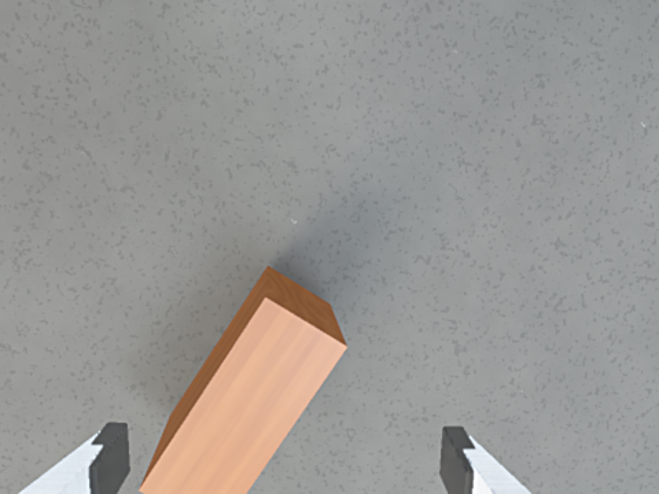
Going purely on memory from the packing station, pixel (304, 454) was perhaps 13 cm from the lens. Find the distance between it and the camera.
Around 30.1 cm

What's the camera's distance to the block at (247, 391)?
Around 21.6 cm

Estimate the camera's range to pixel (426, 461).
Around 31.2 cm

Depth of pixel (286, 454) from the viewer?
Around 29.9 cm

